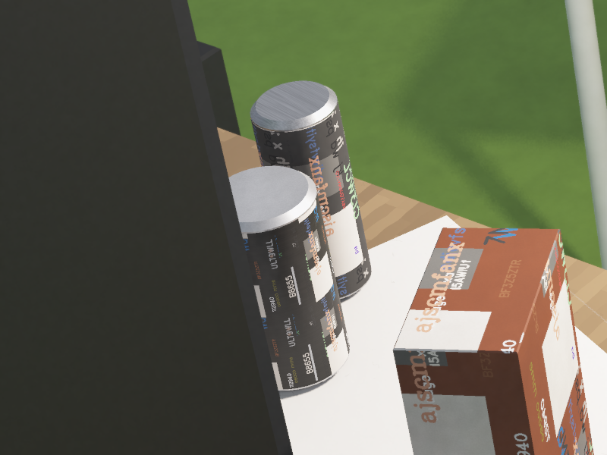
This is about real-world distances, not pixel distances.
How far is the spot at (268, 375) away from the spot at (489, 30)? Approximately 220.3 cm.
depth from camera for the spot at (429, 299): The camera is 127.9 cm from the spot at (429, 299).
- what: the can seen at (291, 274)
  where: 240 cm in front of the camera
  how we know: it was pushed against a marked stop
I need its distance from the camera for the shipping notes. That's 240 cm.
